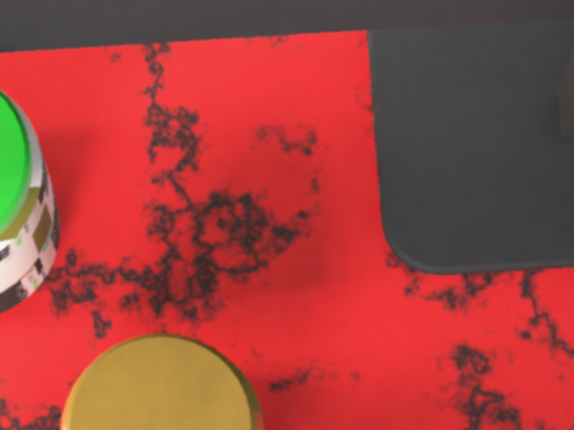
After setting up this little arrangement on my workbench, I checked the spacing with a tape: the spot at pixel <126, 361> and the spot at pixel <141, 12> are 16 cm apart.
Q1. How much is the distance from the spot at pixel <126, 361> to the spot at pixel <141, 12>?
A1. 16 cm

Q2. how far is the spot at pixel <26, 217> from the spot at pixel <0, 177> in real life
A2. 2.8 cm

